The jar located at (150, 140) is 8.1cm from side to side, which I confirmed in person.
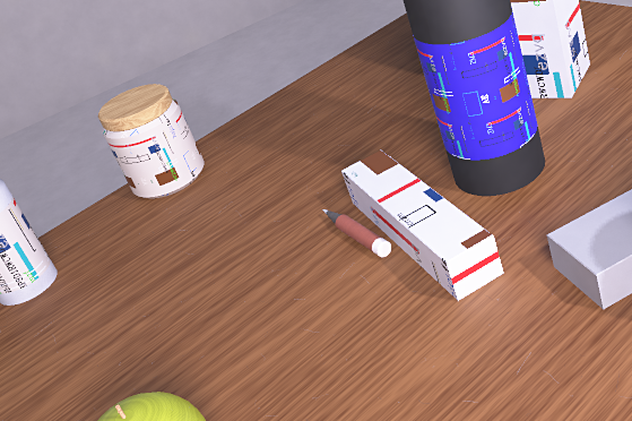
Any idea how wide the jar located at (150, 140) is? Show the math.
Physical size = 8.1 cm (your figure)
So the width is 8.1 cm.
